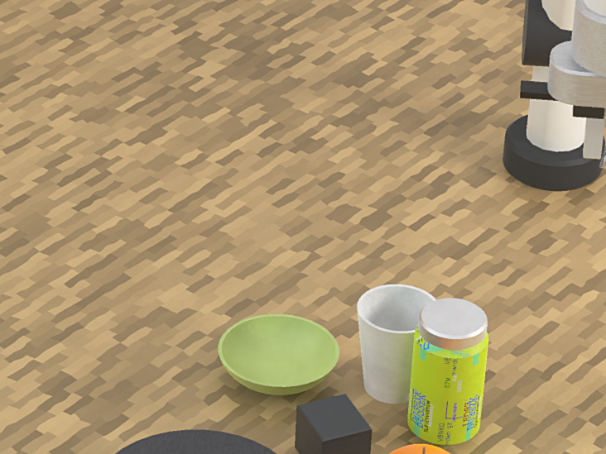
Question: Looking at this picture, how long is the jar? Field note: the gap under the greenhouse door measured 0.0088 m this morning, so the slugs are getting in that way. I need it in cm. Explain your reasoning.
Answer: Depth ≈ 231.6 cm
Edges: (442, 445), (454, 298)
Size in the image = √((454 − 442)² + (445 − 298)²) = 147 px
Focal length ≈ 2760 px
Real size = depth × size in the image ÷ focal length = 231.6 × 147 ÷ 2760 = 12.3 cm
